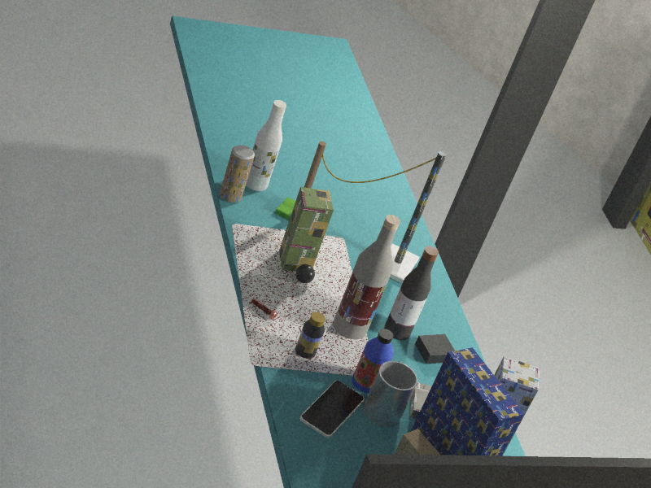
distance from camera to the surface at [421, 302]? 2.7 meters
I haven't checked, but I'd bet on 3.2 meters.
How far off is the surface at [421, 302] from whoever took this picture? 2.7 meters
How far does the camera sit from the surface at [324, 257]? 2.91 meters
